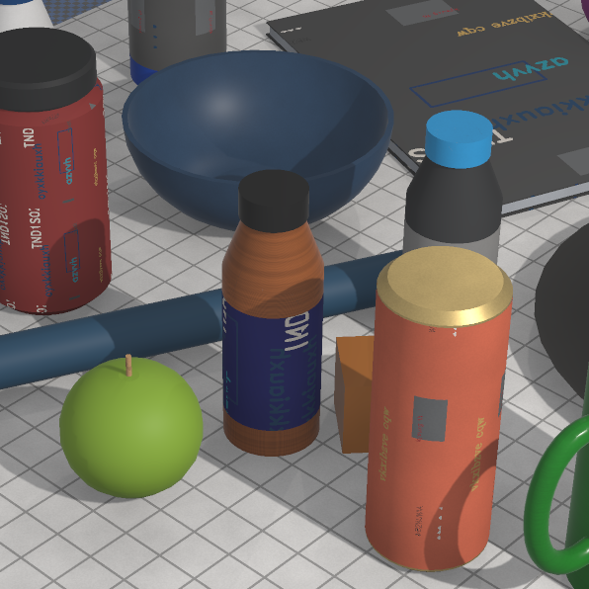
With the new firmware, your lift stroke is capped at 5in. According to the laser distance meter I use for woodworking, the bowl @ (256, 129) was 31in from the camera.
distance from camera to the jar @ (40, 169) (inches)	25.9
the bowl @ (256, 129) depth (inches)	31
